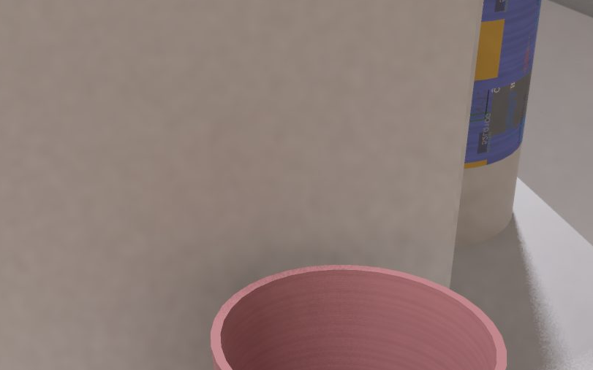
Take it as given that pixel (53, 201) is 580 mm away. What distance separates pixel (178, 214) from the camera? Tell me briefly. Depth: 615 mm.
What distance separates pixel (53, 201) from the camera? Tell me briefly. Depth: 580 mm.
